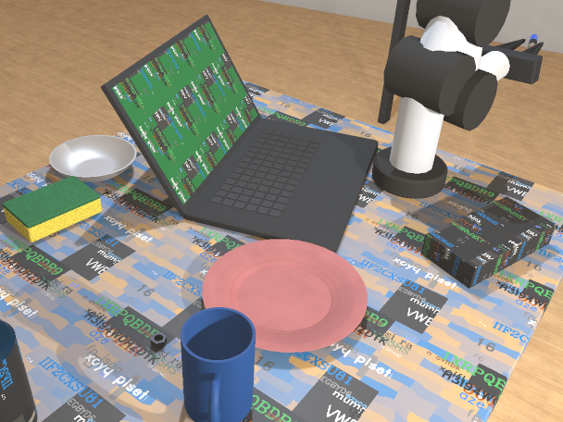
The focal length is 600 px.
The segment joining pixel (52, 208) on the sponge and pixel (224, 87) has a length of 38.5 cm.
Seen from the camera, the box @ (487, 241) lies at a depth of 84.2 cm.
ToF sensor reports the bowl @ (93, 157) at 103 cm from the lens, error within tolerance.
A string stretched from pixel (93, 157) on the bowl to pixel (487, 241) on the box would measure 65.1 cm.
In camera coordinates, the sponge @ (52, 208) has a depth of 85.7 cm.
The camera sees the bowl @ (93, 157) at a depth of 103 cm.
